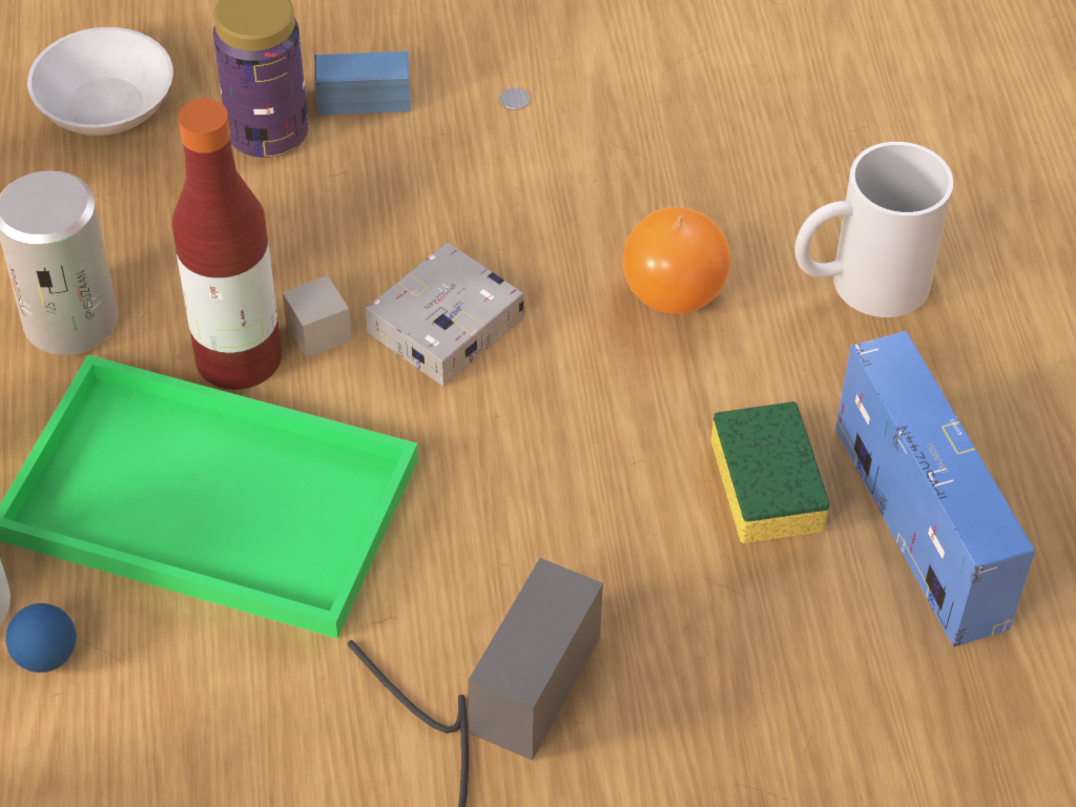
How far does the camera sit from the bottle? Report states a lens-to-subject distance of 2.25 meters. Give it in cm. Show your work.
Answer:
Distance from the camera = 225.0 cm (as stated)
So the depth is 225.0 cm.
